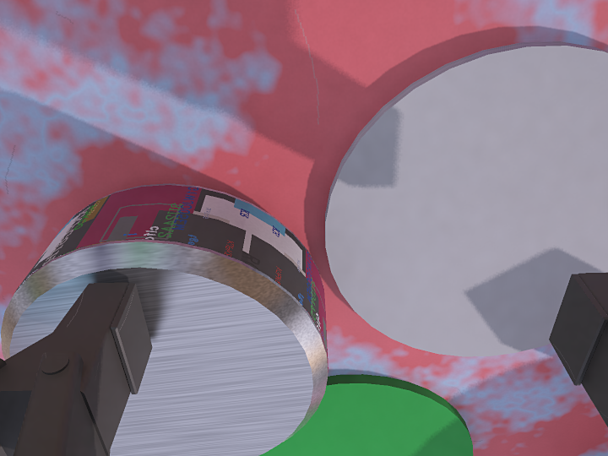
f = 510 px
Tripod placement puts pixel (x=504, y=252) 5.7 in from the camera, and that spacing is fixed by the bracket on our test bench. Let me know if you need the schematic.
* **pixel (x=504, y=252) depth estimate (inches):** 5.7
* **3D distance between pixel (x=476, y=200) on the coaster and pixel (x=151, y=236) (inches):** 3.3
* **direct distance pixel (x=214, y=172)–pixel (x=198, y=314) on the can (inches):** 1.6
